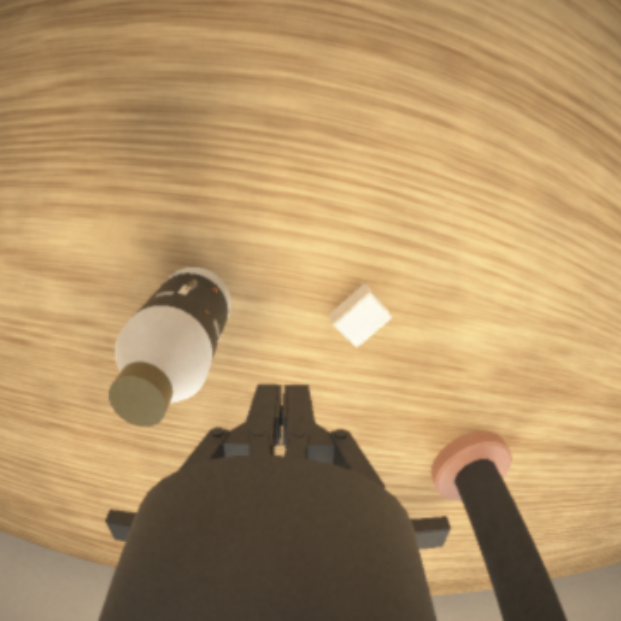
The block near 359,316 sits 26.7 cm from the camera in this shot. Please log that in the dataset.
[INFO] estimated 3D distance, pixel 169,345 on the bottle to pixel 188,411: 16.2 cm
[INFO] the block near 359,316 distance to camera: 26.7 cm
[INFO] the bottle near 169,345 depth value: 18.1 cm
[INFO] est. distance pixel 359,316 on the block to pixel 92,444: 30.1 cm
